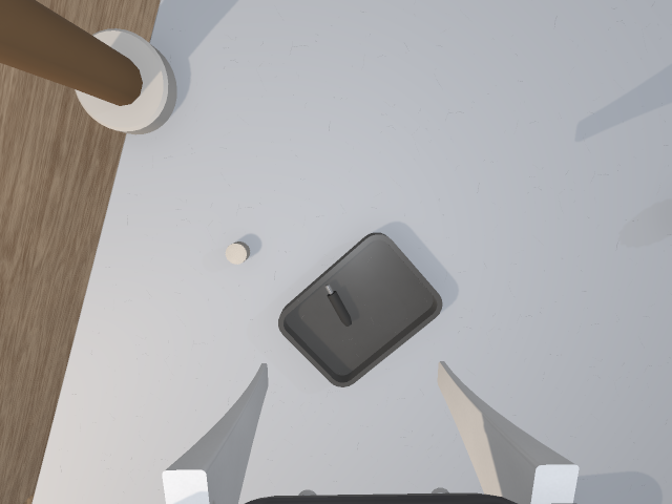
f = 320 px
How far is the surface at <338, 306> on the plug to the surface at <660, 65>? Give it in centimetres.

39.9 centimeters

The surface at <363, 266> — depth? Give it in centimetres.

34.8 centimeters

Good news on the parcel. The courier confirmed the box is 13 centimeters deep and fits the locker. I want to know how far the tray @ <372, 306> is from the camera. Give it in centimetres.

35.7 centimeters

